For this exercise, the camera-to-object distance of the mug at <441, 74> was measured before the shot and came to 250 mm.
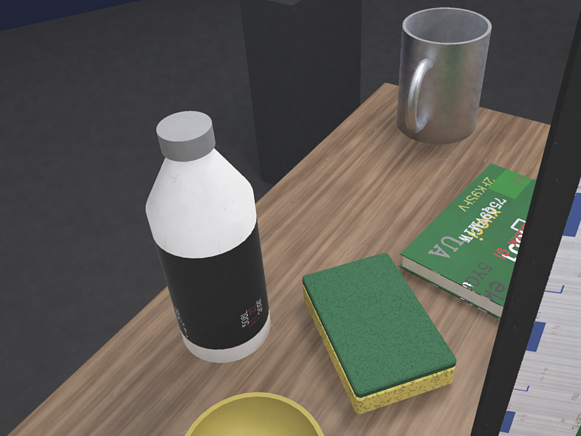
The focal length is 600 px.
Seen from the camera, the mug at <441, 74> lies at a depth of 250 mm.
